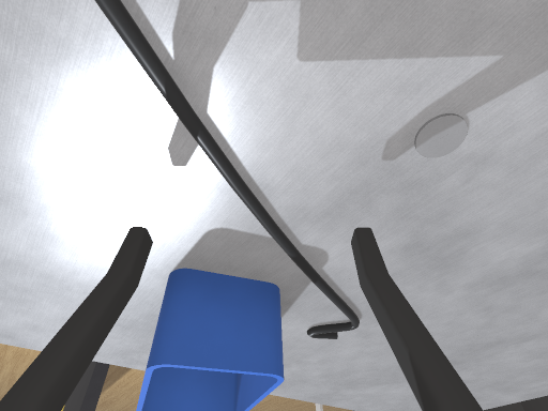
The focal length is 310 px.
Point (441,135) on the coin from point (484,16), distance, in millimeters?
46

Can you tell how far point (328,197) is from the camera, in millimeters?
166

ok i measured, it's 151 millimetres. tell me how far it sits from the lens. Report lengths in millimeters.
151

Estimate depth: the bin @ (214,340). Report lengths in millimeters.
165

